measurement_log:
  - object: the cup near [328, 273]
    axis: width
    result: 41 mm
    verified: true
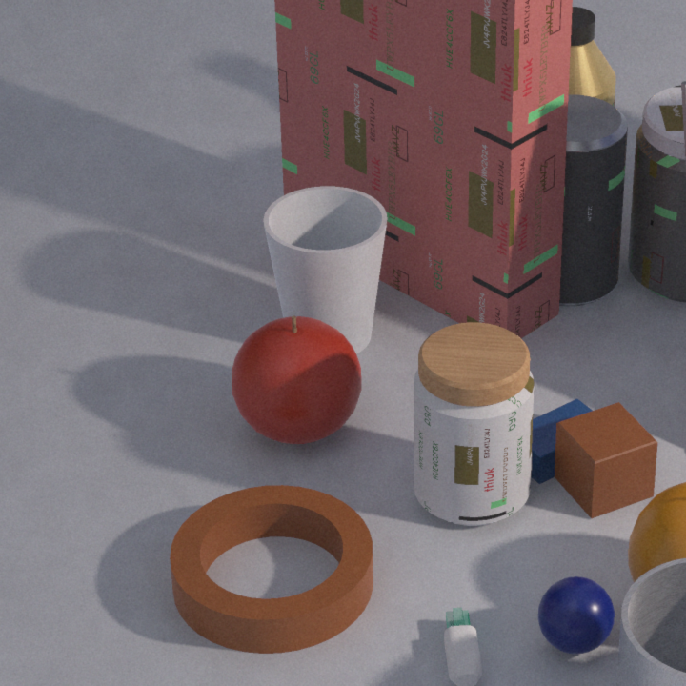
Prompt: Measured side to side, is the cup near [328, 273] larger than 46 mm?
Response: Nope

